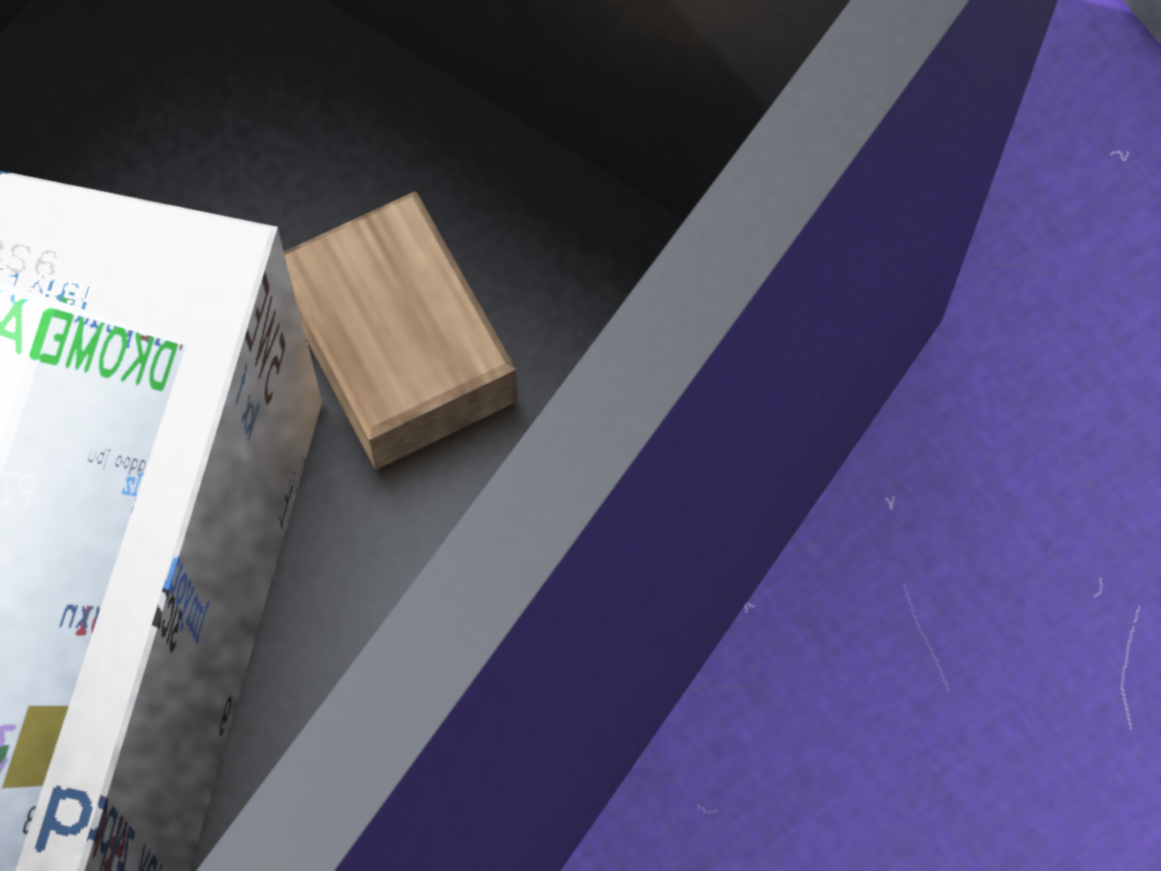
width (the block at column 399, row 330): 1.2 inches
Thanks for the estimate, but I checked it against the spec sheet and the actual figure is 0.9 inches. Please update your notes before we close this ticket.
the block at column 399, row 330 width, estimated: 0.9 inches
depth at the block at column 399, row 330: 12.4 inches
